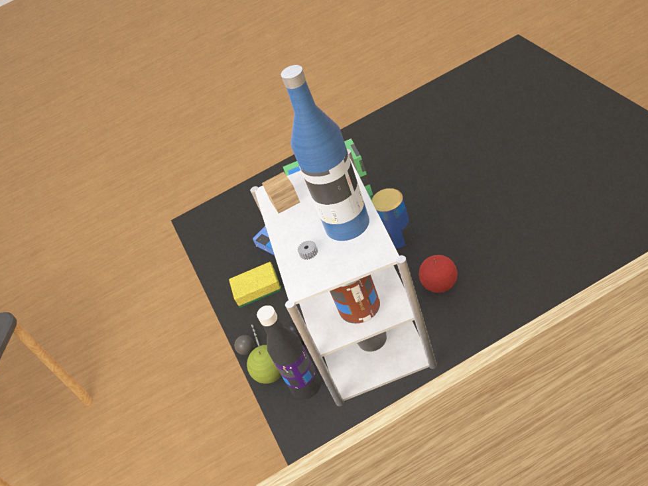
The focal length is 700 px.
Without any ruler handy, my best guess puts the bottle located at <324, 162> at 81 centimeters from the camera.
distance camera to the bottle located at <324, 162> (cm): 101.5
